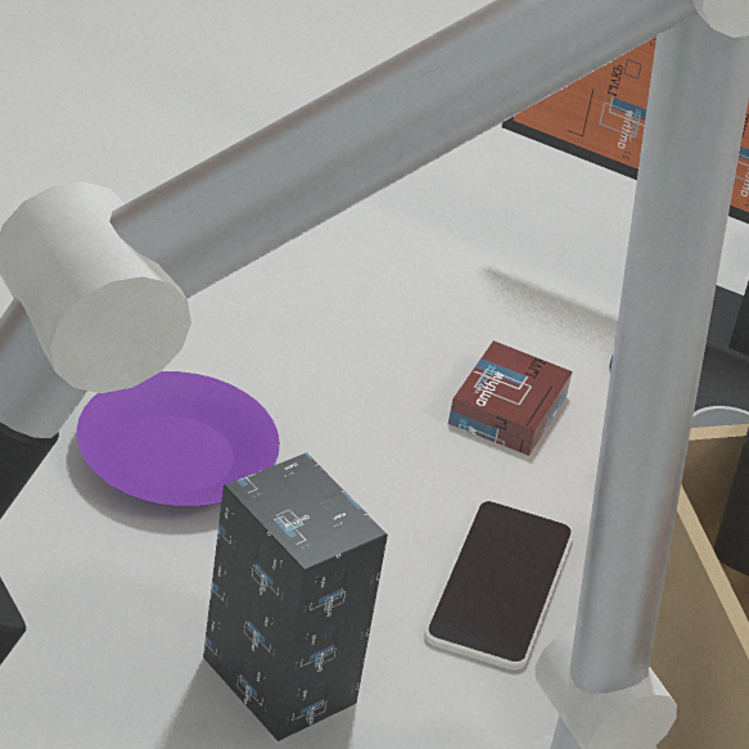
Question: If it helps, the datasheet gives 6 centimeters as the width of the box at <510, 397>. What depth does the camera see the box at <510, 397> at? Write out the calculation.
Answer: Actual size = 6.0 cm (given)
Endpoints: (467, 380), (554, 414)
Size in pixels = sqrt((554 - 467)^2 + (414 - 380)^2) = 93 px
Focal length ≈ 2350 px
Distance = focal length * actual size / size in pixels = 2350 * 6.0 / 93 = 151.6 cm
